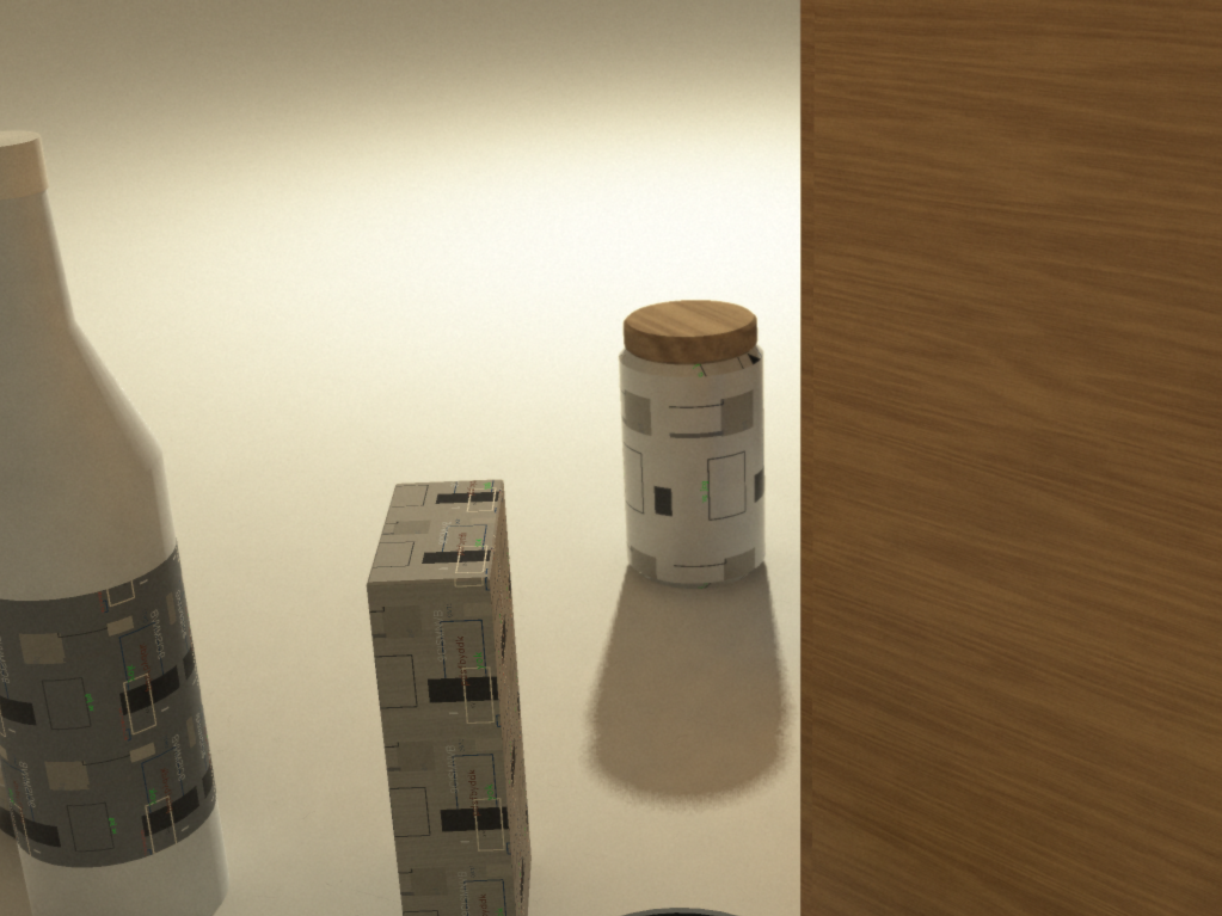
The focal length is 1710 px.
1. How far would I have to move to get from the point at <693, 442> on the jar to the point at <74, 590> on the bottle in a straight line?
Looks like 37.2 centimeters.
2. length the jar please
Roughly 15.3 centimeters at its longest.
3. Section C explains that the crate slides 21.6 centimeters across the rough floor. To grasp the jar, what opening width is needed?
About 7.4 centimeters across.
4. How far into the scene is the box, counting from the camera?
The box sits about 57.5 centimeters away.
